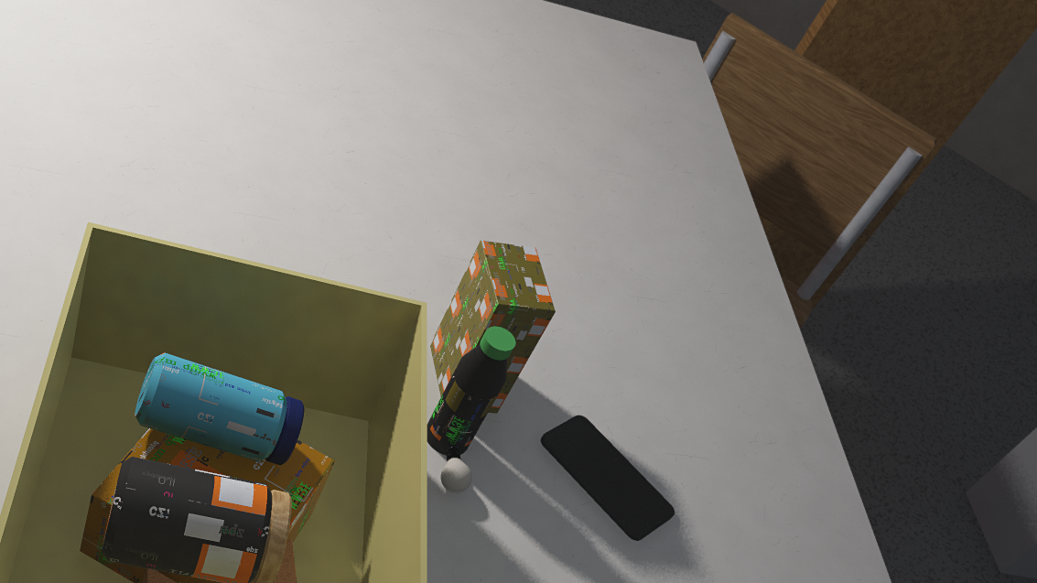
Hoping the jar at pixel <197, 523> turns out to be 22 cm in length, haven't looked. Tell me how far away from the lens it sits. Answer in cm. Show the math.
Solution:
Physical size ~ 12.7 cm
Edges: (111, 507), (286, 542)
Apparent size = sqrt((286 - 111)**2 + (542 - 507)**2) = 178 px
Focal length ~ 1200 px
Distance = focal length * physical size / apparent size = 1200 * 12.7 / 178 = 85.6 cm
